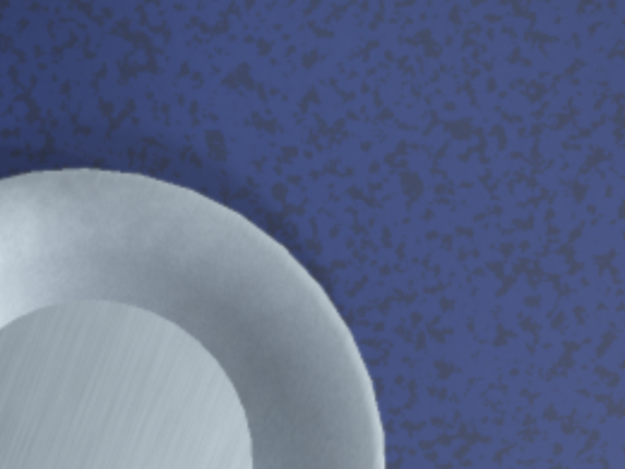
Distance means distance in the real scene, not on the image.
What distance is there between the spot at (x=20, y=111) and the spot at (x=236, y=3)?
~6 cm

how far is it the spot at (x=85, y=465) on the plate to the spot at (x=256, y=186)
~8 cm

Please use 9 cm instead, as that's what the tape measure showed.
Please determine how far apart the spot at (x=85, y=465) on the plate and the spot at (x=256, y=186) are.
9 cm

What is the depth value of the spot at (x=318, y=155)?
~28 cm

